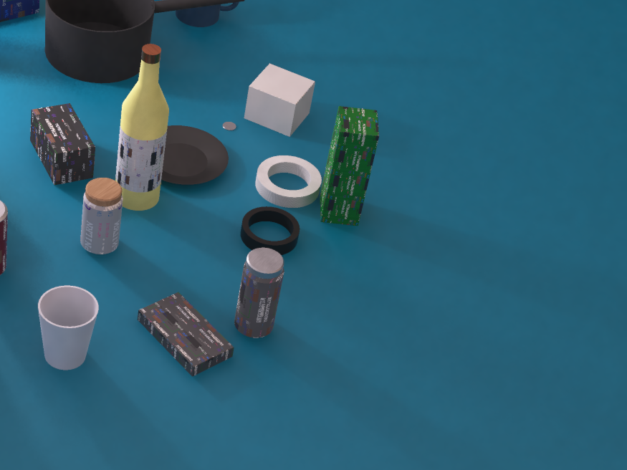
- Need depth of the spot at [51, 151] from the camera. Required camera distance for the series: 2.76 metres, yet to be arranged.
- 2.51 metres
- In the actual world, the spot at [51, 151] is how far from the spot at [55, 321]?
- 0.38 metres
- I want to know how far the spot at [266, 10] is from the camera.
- 3.03 metres
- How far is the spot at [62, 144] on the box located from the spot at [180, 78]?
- 0.38 metres
